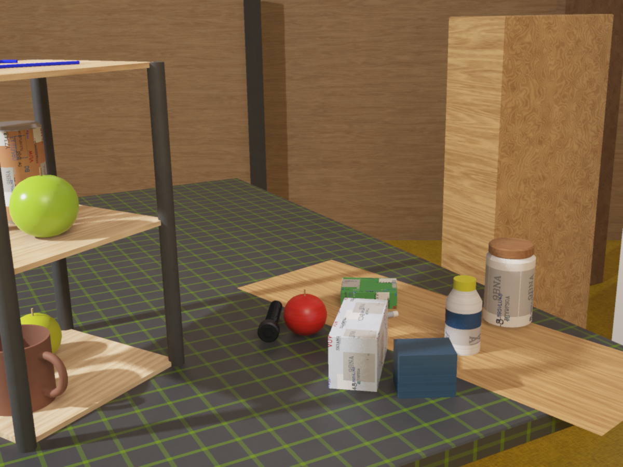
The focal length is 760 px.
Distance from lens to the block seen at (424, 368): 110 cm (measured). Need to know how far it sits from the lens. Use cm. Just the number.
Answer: 110
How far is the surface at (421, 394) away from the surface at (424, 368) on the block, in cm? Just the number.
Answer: 4.1
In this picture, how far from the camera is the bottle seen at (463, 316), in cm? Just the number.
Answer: 122.9
